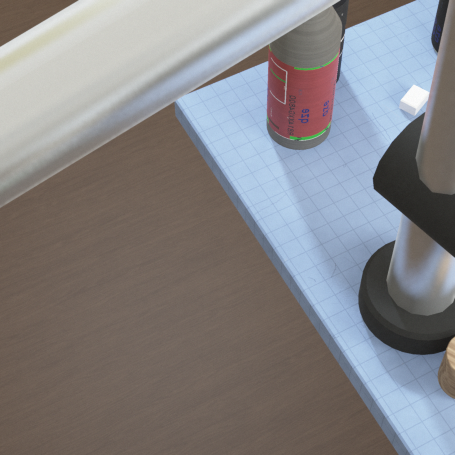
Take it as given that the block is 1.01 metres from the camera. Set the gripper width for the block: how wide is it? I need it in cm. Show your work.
Depth ≈ 101.0 cm, as given
Edges: (406, 93), (422, 106)
Size in the image = √((422 - 406)² + (106 - 93)²) = 21 px
Focal length ≈ 1010 px
True size = depth × size in the image / focal length = 101.0 × 21 / 1010 = 2.1 cm
